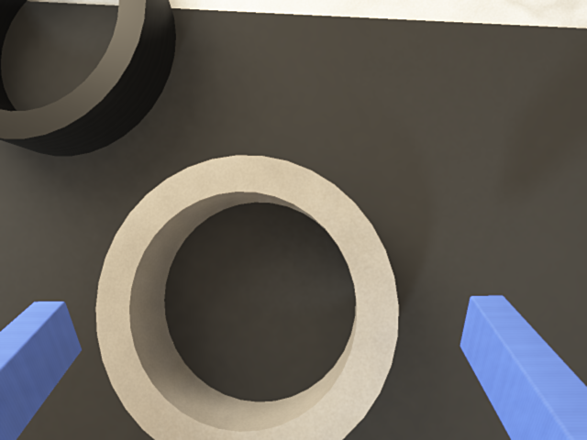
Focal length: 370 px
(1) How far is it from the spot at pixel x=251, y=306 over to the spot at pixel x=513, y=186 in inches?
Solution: 4.2 in
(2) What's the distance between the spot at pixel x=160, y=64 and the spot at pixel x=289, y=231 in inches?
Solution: 3.4 in
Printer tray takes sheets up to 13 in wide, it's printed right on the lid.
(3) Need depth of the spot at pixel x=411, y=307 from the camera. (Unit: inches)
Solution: 5.3 in
